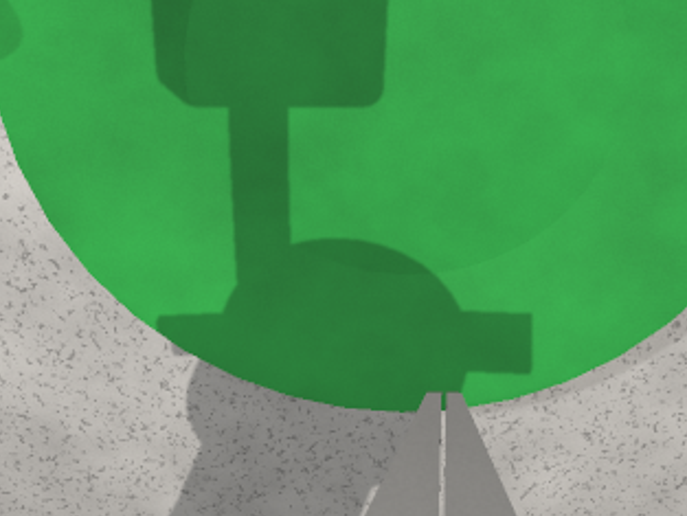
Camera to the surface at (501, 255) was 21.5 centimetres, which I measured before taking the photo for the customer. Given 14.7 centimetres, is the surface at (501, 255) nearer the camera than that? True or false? False
